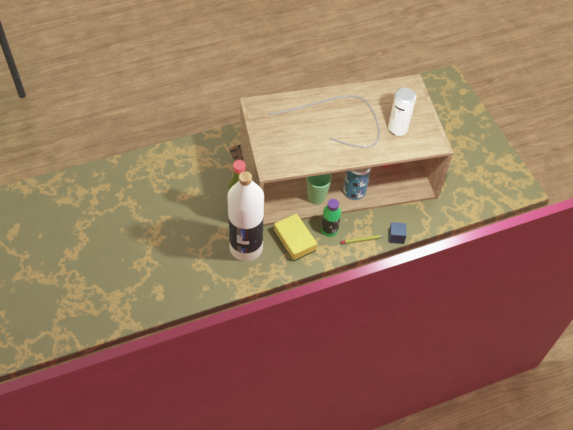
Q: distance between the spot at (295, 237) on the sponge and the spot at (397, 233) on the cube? 0.27 meters
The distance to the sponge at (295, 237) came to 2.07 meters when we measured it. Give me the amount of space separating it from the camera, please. 2.07 meters
